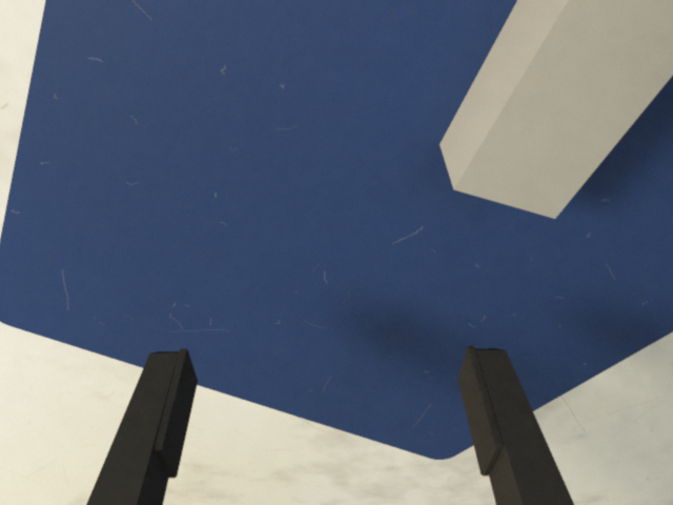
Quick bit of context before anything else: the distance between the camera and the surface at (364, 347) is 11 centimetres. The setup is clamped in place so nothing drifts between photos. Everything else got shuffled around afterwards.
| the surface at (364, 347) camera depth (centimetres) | 11 |
